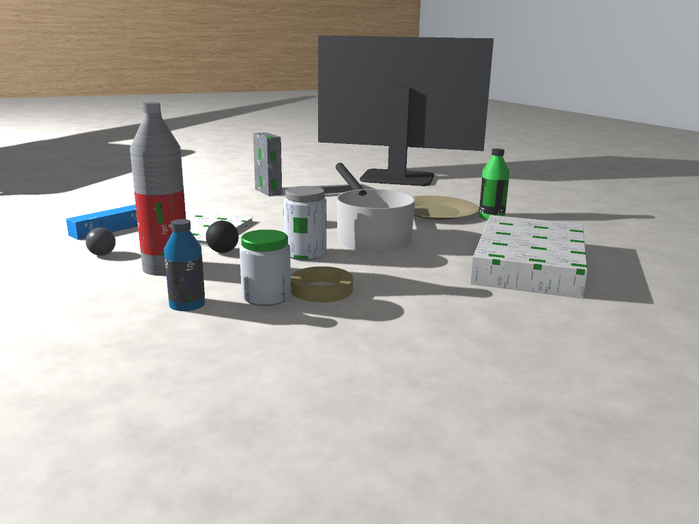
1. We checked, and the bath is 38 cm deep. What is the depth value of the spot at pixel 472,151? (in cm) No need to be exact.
roughly 246 cm
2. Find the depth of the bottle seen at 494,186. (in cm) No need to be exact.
roughly 153 cm
